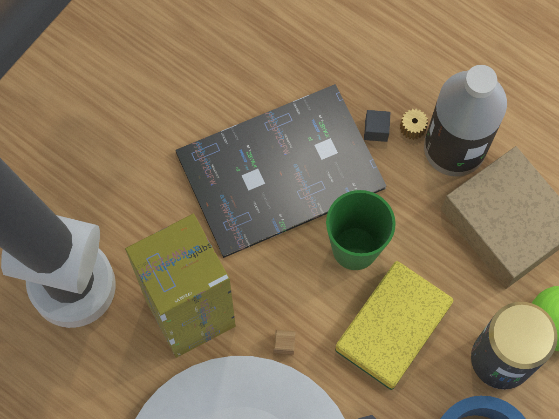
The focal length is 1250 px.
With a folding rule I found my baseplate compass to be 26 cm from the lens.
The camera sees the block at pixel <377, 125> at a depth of 136.6 cm.
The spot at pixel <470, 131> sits 125.2 cm from the camera.
